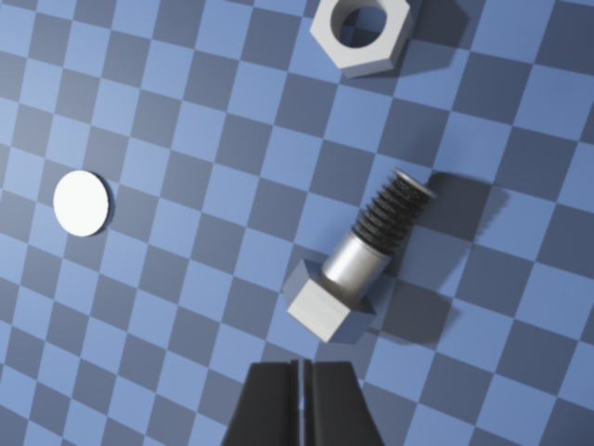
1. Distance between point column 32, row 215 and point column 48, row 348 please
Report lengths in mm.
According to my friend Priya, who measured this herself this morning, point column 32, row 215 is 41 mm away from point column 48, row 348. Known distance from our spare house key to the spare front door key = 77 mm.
41 mm
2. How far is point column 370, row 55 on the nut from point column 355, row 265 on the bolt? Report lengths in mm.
45 mm
